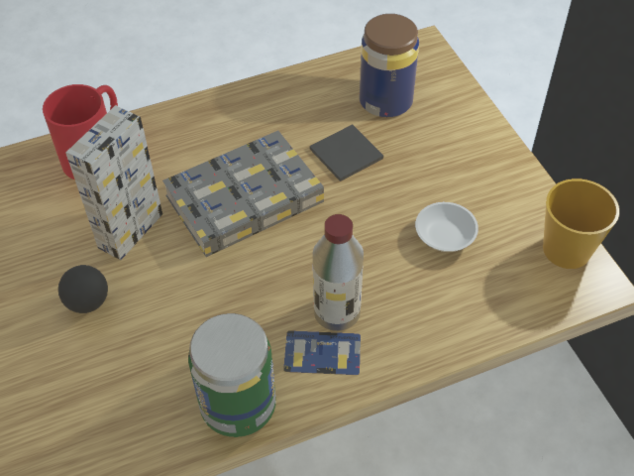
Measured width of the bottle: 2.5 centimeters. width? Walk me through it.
Actual size ≈ 2.5 cm (as stated)
Answer: 2.5 cm
